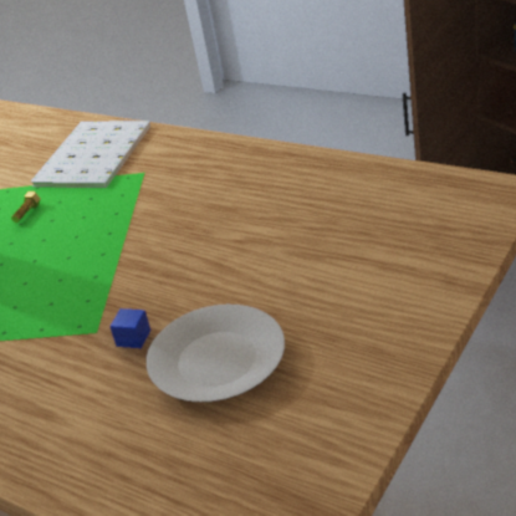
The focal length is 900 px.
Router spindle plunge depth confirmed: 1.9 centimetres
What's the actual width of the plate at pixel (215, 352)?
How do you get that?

Distance: about 116.1 cm
Edges: (148, 372), (281, 332)
Span in the image = sqrt((281 - 148)^2 + (372 - 332)^2) = 139 px
Physical span = distance * span in the image / focal length = 116.1 * 139 / 900 = 17.9 cm
